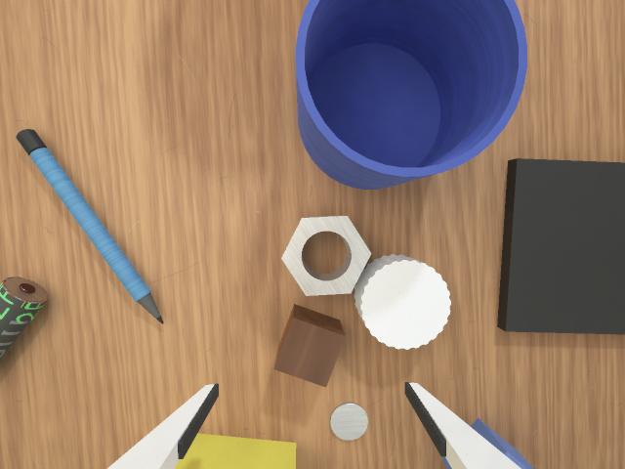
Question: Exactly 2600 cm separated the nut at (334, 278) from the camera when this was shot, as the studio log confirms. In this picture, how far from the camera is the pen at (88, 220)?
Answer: Looks like 19.1 cm.

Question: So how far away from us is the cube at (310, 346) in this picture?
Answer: Somewhere near 17.9 cm.

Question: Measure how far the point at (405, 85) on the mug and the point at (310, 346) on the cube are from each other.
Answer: Around 14.2 cm.

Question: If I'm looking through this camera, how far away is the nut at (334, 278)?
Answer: I think there's been a mix-up: it looks like 18.6 cm, not 2600 cm.

